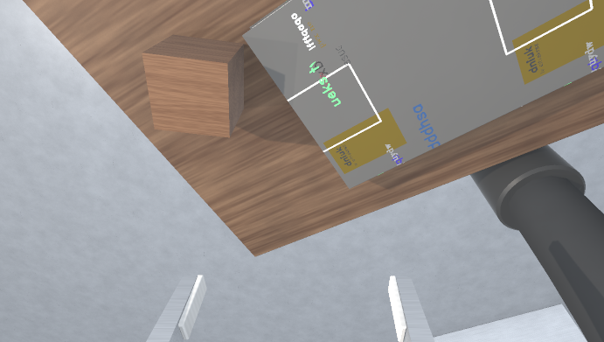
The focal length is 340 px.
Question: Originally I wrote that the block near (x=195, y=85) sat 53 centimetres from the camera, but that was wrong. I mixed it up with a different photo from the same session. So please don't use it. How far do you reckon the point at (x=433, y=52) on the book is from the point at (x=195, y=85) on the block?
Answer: 18.4 centimetres.

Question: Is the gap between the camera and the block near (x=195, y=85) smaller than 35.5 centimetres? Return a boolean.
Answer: True

